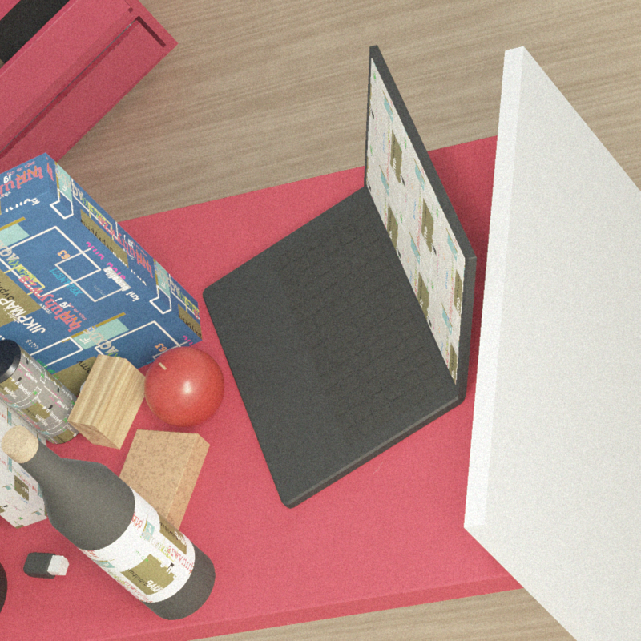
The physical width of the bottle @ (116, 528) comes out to 0.07 meters.
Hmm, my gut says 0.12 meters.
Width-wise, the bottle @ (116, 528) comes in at 0.07 meters.
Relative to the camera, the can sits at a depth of 3.56 meters.
